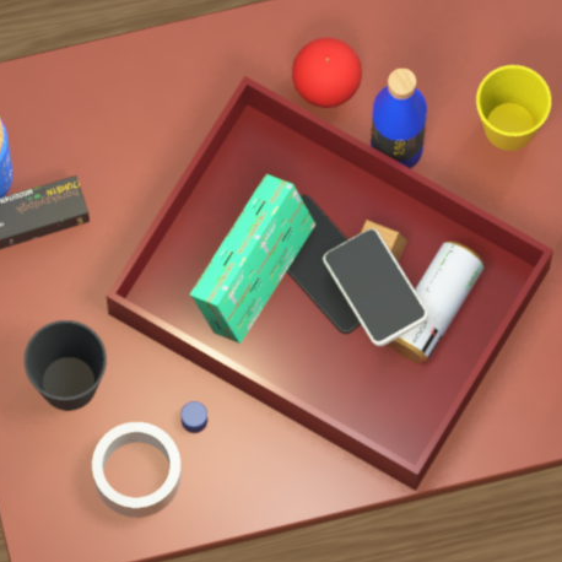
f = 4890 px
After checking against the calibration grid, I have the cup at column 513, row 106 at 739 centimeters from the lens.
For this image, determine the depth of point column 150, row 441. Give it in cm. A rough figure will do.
722
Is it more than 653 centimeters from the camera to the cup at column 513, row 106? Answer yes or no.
Yes.
